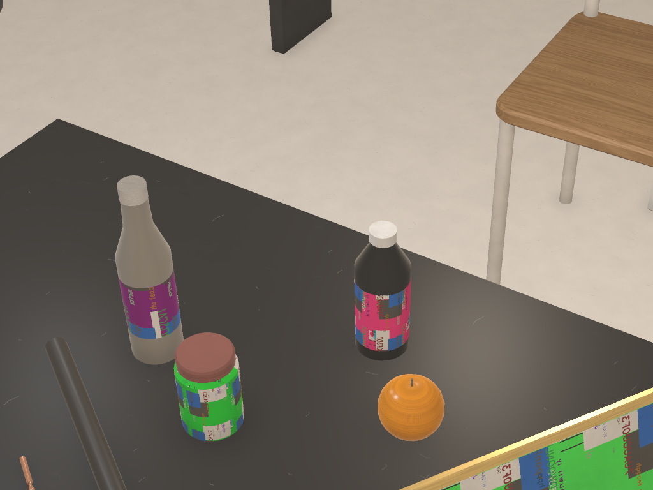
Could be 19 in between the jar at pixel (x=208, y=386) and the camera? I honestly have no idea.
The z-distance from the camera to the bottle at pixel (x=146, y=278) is 48 in.
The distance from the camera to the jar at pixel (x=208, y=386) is 45 in.
